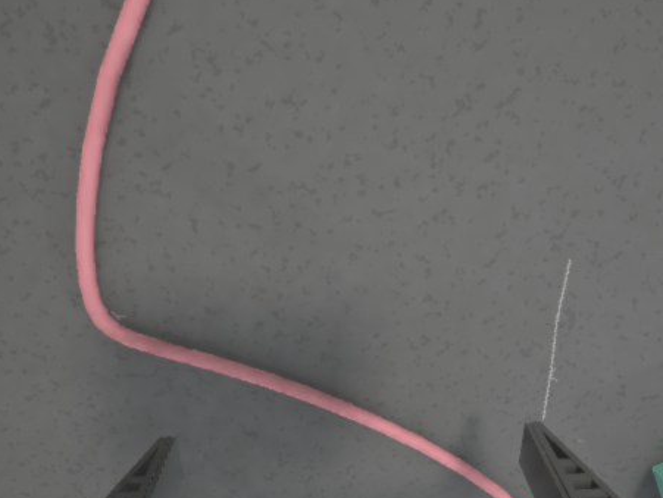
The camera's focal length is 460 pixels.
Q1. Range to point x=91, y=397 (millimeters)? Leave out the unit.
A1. 123

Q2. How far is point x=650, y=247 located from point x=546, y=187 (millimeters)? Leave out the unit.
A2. 32

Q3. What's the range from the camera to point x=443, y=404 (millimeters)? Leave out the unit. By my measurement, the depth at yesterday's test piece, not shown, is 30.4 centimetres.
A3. 127

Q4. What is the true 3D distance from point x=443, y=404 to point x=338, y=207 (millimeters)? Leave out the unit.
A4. 63

